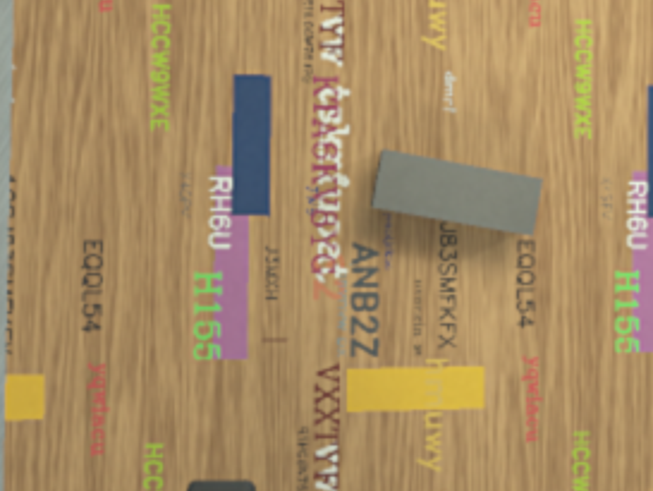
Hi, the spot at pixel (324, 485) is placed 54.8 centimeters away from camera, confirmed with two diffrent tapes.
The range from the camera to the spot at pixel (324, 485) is 54.8 centimeters.
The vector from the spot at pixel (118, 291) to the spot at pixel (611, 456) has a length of 39.1 centimeters.
